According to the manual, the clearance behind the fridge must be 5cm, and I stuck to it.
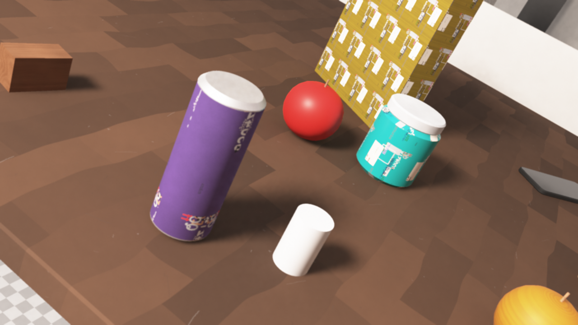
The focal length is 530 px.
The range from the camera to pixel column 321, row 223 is 44cm.
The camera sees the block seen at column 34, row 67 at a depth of 51cm.
